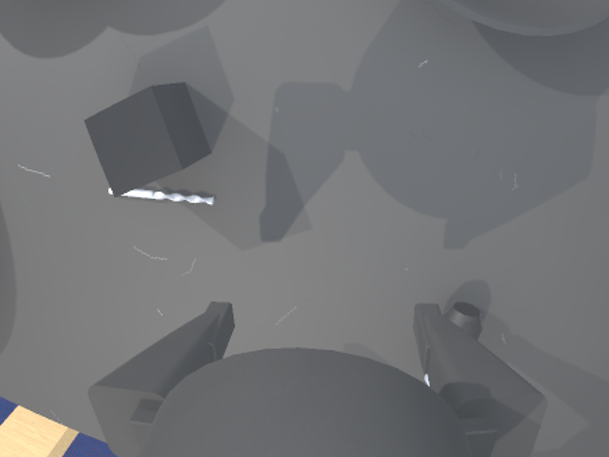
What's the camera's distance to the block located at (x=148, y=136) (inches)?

about 6.5 inches

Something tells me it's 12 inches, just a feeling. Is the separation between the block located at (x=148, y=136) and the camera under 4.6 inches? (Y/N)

N

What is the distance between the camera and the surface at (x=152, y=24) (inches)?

about 7.1 inches

